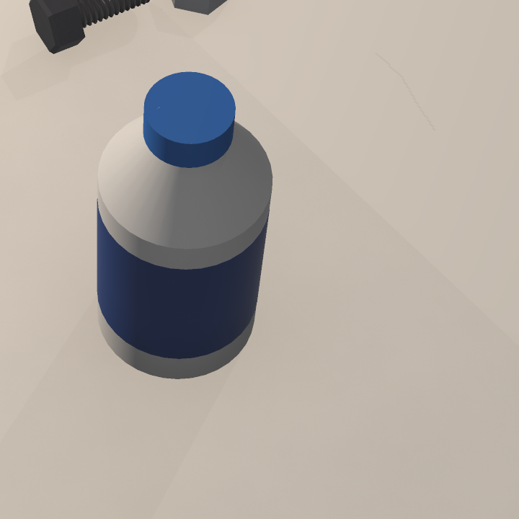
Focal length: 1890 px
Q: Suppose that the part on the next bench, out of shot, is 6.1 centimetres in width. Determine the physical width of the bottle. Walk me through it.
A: Distance from the camera ≈ 65.2 cm
Opposite edges: (98, 224), (267, 225)
Apparent size = √((267 − 98)² + (225 − 224)²) = 169 px
Actual size = distance from the camera × apparent size ÷ focal length = 65.2 × 169 ÷ 1890 = 5.8 cm
